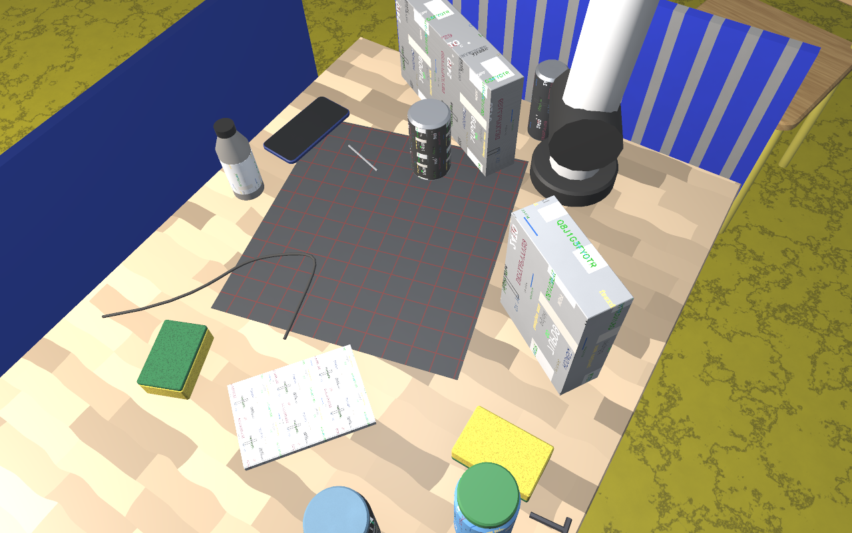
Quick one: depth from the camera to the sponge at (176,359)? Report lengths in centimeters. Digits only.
84.5
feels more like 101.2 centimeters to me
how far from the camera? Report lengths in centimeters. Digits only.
84.5
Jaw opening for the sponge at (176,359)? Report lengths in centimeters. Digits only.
7
